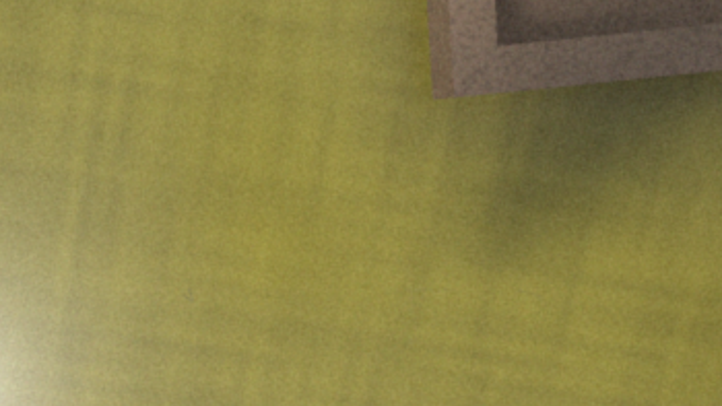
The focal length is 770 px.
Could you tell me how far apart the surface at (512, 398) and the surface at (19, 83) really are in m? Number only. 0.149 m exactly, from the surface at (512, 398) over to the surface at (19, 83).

0.149

